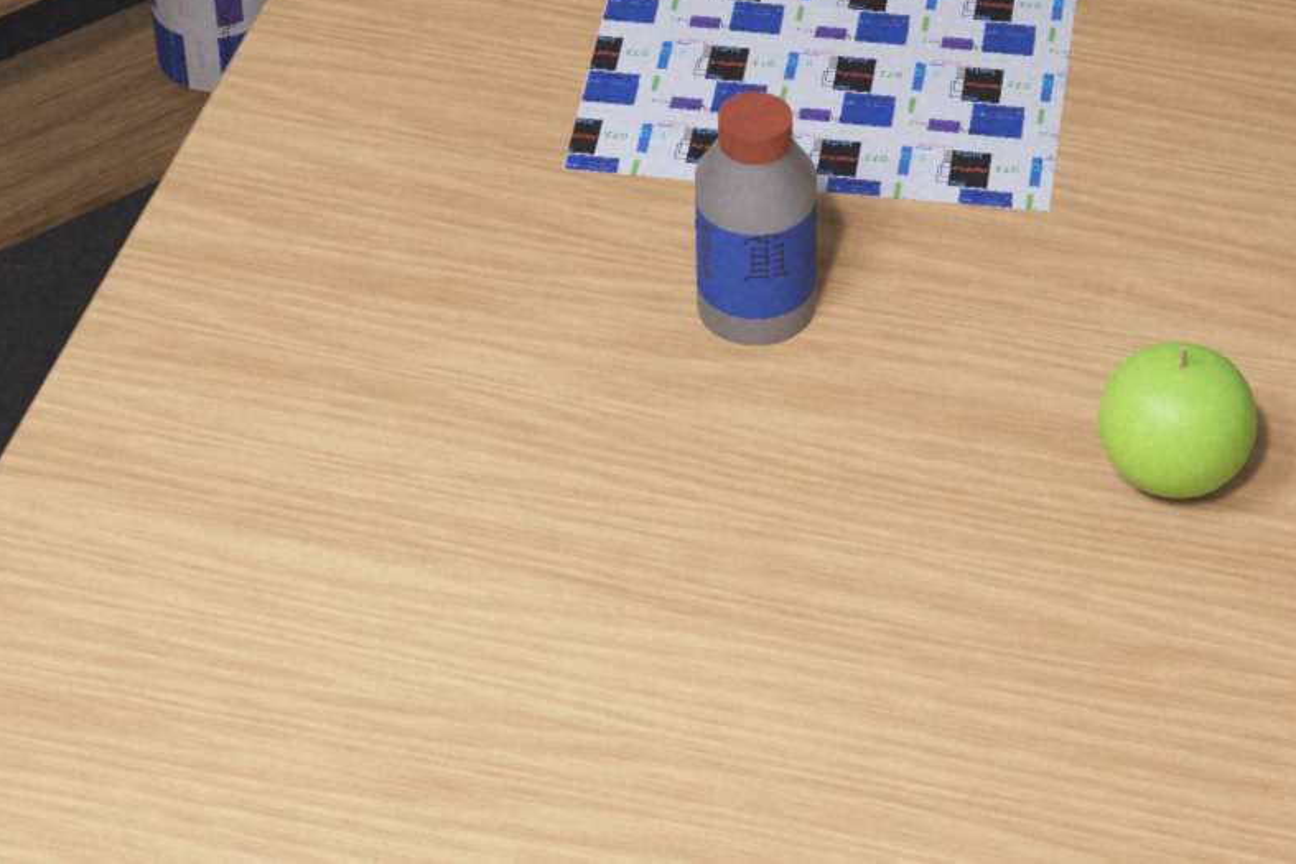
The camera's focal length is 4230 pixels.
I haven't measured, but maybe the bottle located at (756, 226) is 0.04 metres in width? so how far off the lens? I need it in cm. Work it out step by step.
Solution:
True span ≈ 4.9 cm
Edges: (695, 218), (815, 218)
Span in the image = 815 − 695 = 120 px
Depth = focal length × true span / span in the image = 4230 × 4.9 / 120 = 172.7 cm
